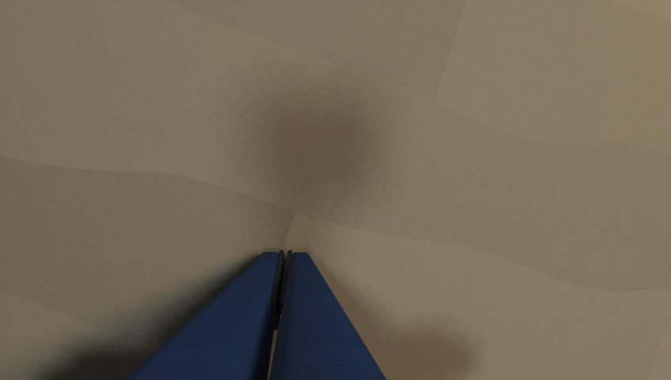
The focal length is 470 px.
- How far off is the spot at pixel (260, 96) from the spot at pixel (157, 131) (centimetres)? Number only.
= 2.8
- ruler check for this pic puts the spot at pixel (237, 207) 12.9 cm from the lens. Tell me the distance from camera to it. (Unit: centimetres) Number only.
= 12.9
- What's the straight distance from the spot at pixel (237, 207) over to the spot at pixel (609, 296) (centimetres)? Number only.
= 12.7
